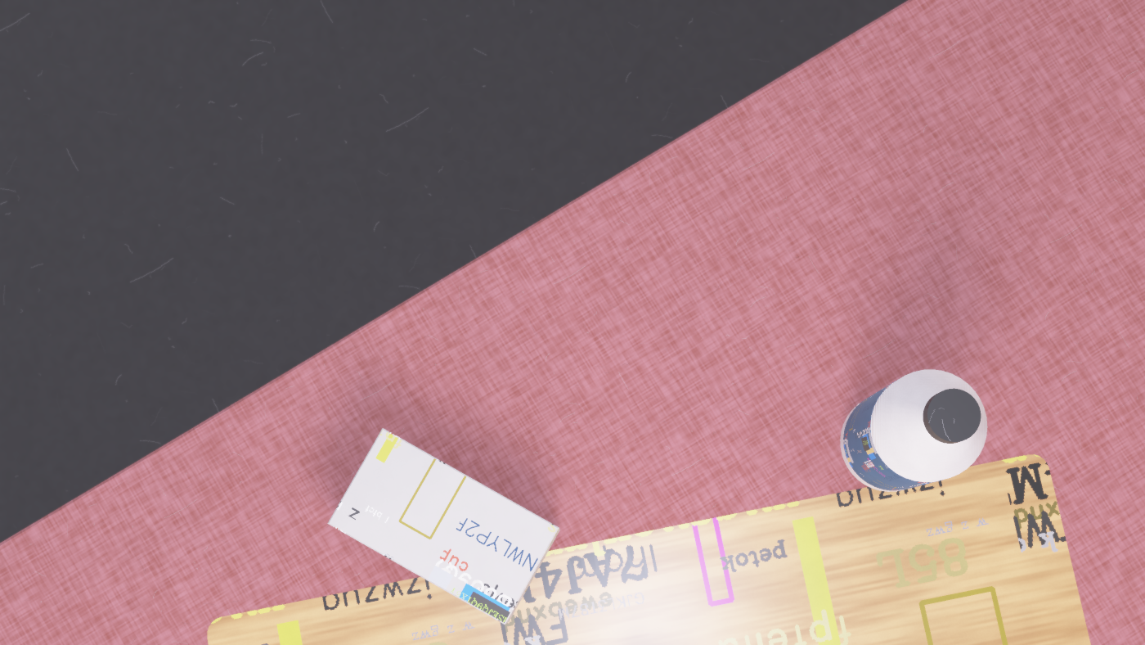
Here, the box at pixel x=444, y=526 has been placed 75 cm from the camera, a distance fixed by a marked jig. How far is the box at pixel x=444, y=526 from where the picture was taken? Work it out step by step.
Distance = 75.0 cm (as stated)
So the depth is 75.0 cm.
